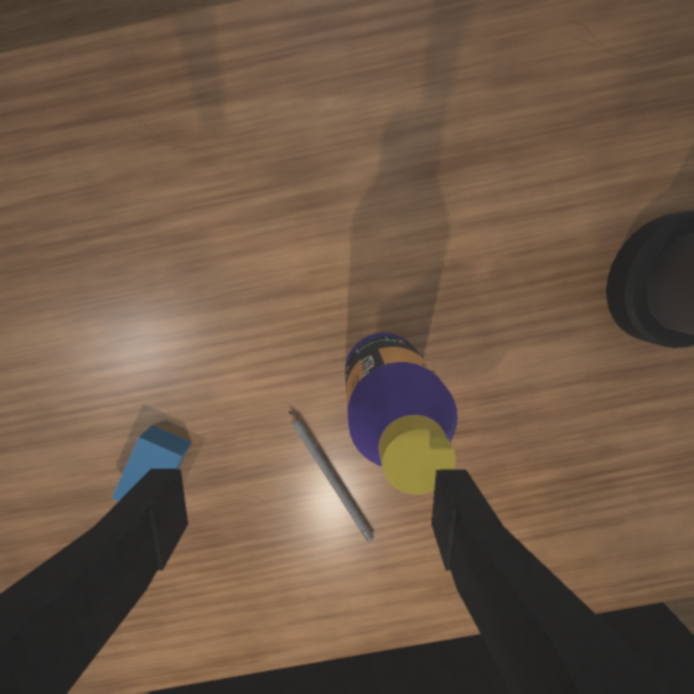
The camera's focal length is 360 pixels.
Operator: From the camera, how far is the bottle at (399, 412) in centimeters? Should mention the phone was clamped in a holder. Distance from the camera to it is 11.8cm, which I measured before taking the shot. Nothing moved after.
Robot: 11.8
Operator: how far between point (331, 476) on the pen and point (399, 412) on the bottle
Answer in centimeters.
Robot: 10.6
